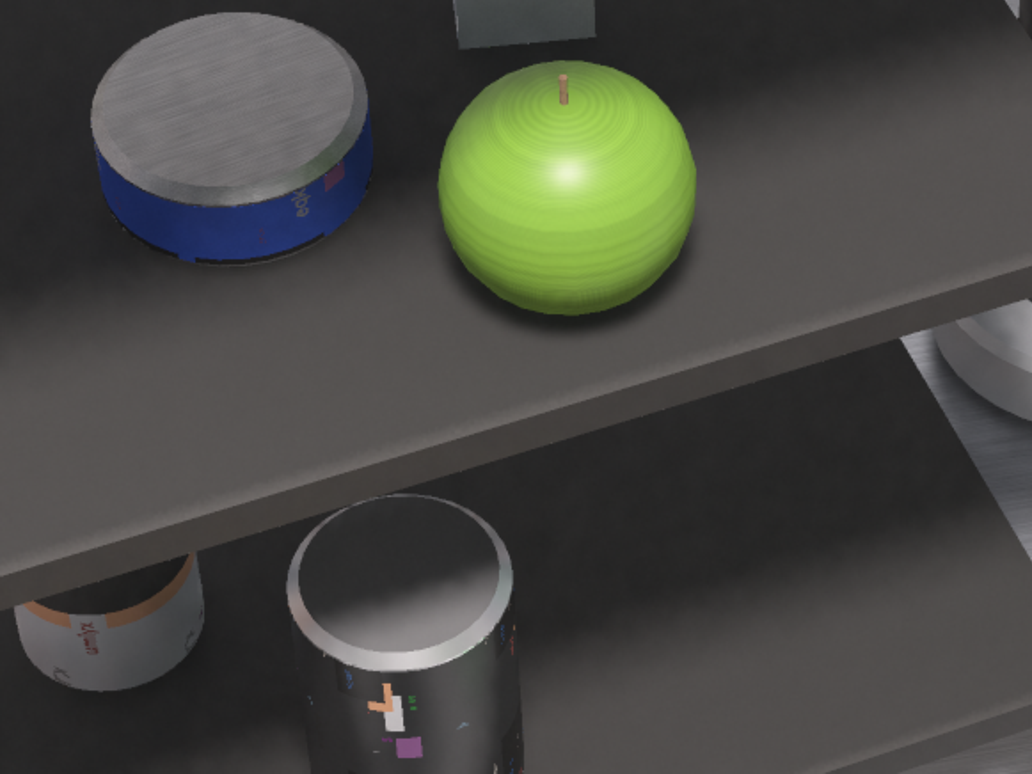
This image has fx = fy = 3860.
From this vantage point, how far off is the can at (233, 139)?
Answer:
Approximately 117.6 centimetres
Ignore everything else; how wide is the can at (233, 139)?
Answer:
Approximately 8.3 centimetres
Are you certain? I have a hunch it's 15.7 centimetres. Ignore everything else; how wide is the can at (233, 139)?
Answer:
Approximately 8.3 centimetres
